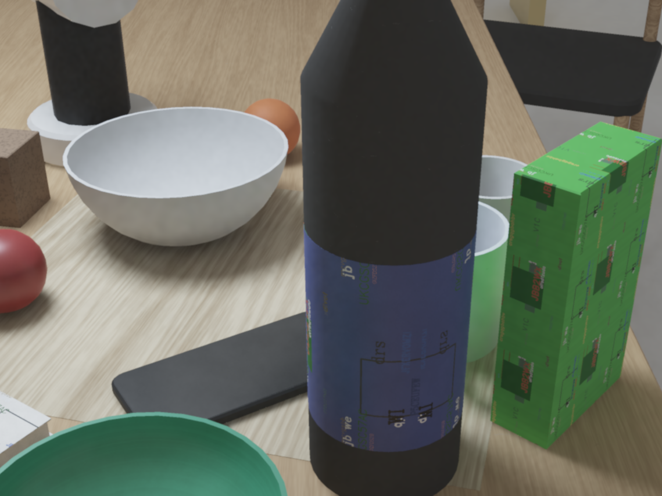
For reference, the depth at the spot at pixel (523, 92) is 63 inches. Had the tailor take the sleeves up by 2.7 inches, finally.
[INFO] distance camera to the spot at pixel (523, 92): 63 inches
